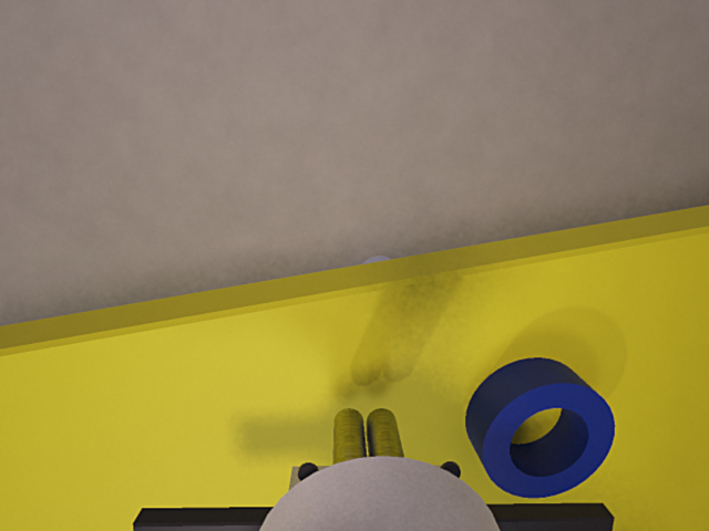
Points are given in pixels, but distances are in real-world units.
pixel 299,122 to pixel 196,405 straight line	728 millimeters
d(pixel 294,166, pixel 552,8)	563 millimeters
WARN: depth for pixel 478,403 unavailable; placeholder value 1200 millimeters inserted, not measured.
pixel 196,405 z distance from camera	168 millimeters
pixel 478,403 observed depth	175 millimeters
